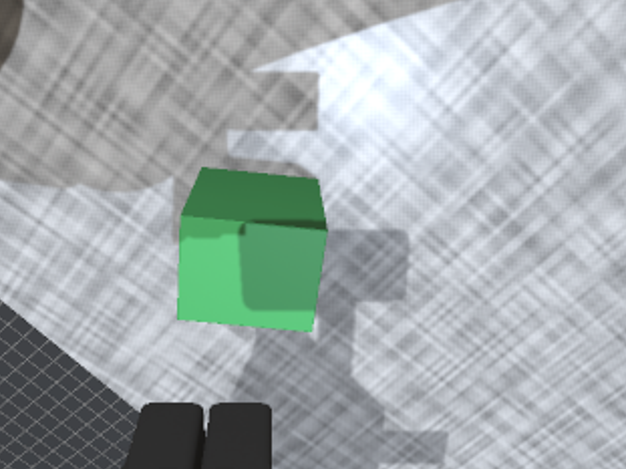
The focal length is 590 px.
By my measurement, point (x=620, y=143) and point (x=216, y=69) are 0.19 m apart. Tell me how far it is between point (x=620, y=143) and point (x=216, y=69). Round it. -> 0.19 m
